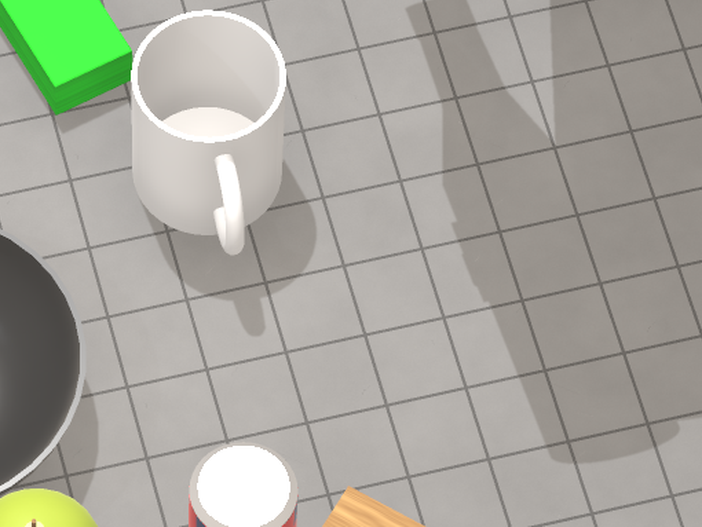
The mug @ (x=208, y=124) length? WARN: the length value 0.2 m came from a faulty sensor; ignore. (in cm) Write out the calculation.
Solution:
Depth ≈ 254.8 cm
Edges: (208, 11), (208, 234)
Apparent size = 234 - 11 = 223 px
Focal length ≈ 4810 px
Physical size = depth × apparent size / focal length = 254.8 × 223 / 4810 = 11.8 cm
